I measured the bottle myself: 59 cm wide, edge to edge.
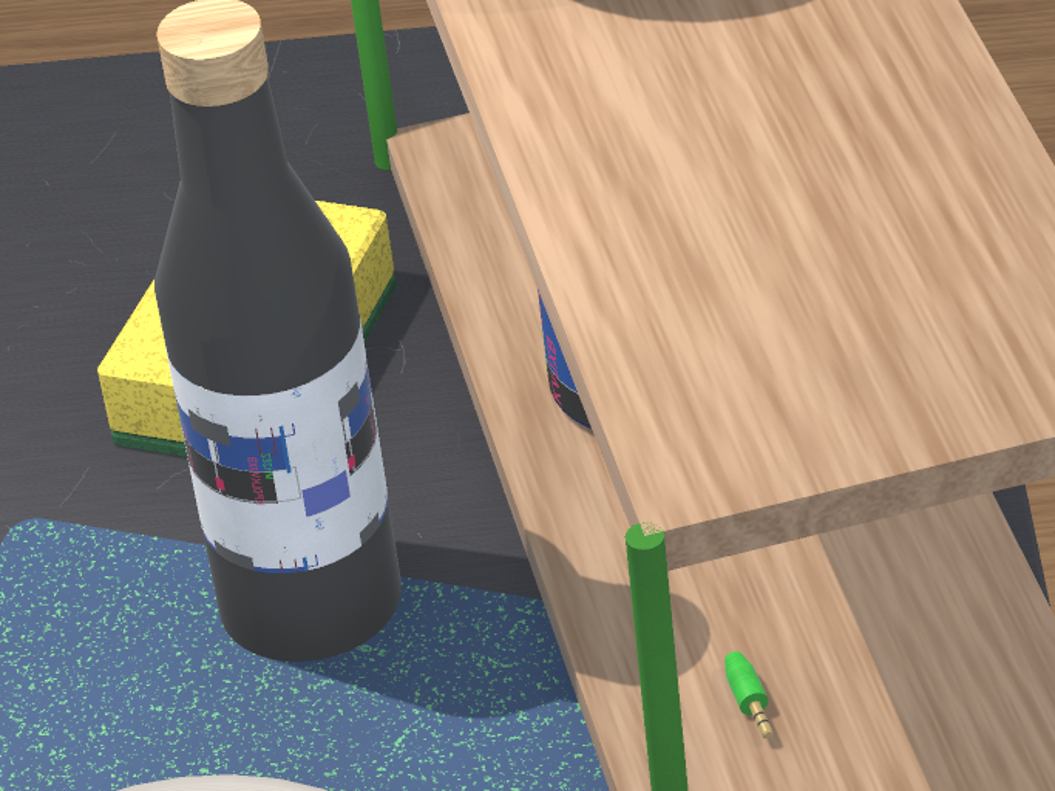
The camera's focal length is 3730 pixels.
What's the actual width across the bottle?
I think there's been a mix-up: it looks like 59mm, not 59 cm.
